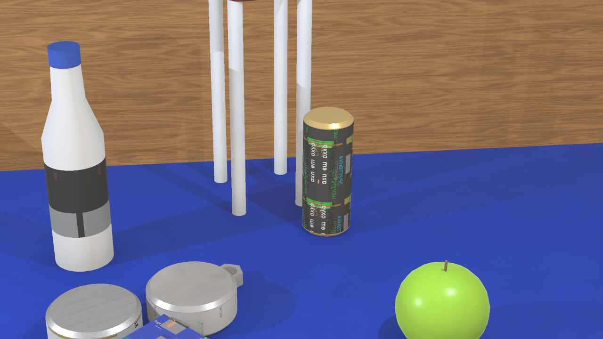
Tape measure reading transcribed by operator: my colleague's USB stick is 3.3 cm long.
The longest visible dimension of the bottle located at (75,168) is 23.6 cm.
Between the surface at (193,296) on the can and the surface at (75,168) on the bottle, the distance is 17.5 cm.
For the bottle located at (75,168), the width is 5.8 cm.
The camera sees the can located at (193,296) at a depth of 90.8 cm.
